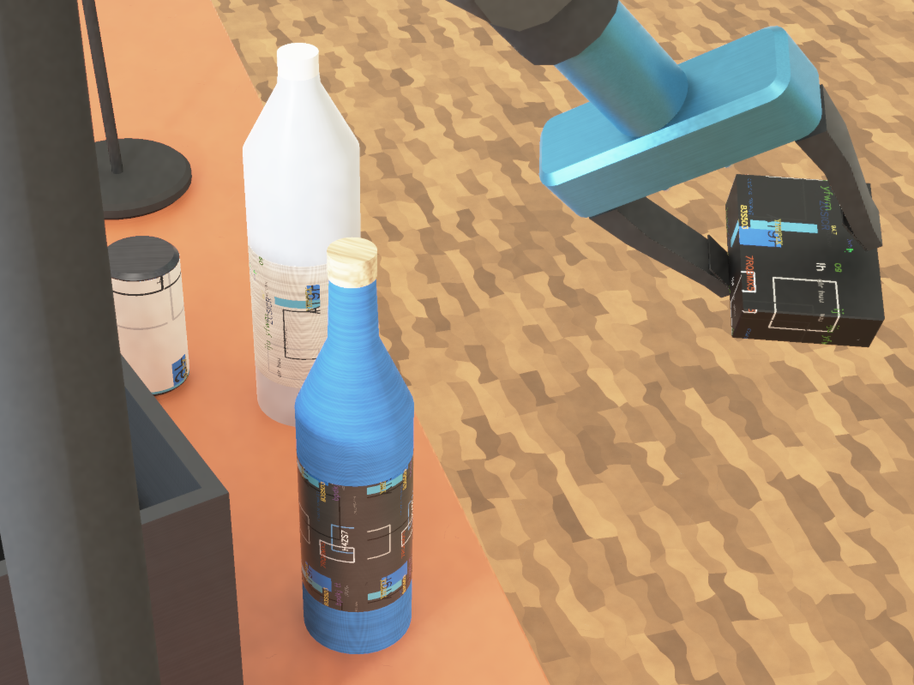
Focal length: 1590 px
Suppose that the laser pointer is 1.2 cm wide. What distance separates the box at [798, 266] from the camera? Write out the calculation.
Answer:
Real size ≈ 7.9 cm
Endpoints: (728, 255), (879, 266)
Size in the image = sqrt((879 - 728)^2 + (266 - 255)^2) = 151 px
Depth = focal length * real size / size in the image = 1590 * 7.9 / 151 = 83.2 cm
